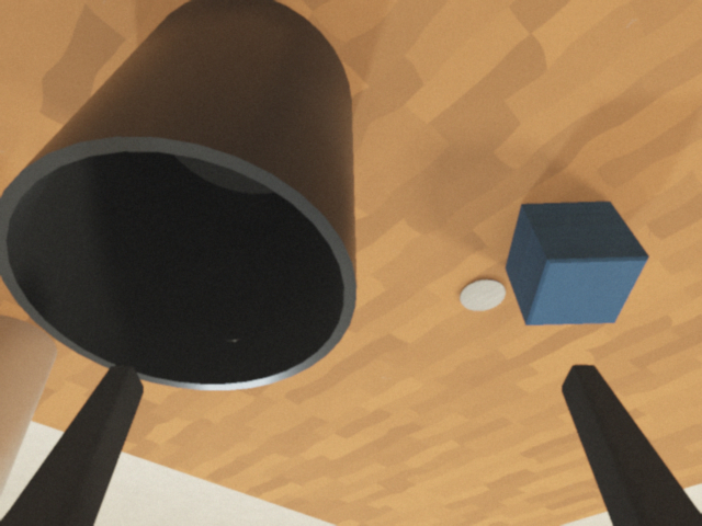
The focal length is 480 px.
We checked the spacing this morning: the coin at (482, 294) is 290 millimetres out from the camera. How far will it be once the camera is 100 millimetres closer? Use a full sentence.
That would be 190 millimetres.
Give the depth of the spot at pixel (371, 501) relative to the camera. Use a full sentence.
The spot at pixel (371, 501) is at a depth of 505 millimetres.
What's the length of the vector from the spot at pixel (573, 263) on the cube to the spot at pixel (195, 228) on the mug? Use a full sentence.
The vector from the spot at pixel (573, 263) on the cube to the spot at pixel (195, 228) on the mug has a length of 168 millimetres.
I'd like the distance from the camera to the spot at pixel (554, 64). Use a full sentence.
Relative to the camera, the spot at pixel (554, 64) sits at a depth of 200 millimetres.
